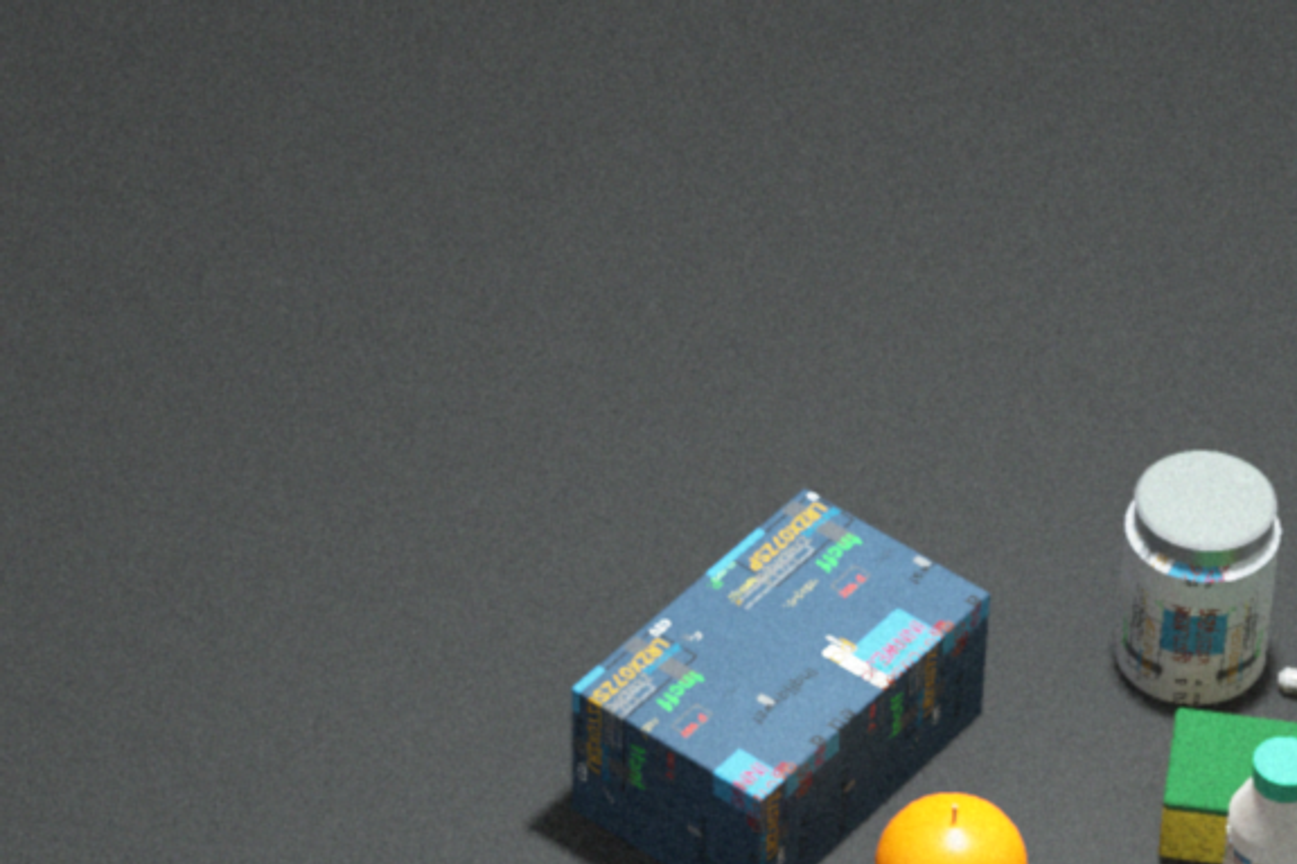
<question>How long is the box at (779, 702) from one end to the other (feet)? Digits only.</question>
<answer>0.7</answer>
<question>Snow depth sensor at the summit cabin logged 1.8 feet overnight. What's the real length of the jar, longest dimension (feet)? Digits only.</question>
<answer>0.4</answer>
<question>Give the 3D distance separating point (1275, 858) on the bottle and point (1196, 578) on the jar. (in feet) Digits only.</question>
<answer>0.6</answer>
